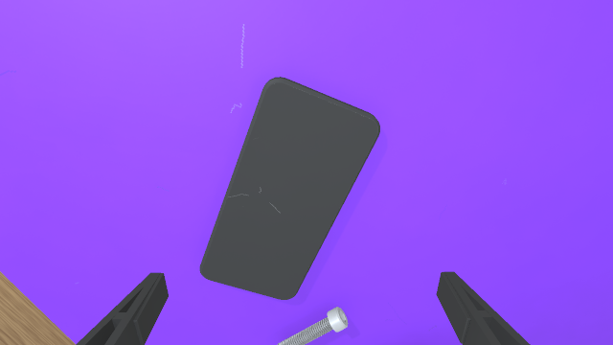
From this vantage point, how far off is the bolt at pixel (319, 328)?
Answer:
24.3 centimeters
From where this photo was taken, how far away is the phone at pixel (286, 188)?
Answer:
19.6 centimeters
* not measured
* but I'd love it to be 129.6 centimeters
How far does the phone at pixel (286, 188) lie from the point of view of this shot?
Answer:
19.6 centimeters
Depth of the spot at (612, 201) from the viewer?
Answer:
22 centimeters
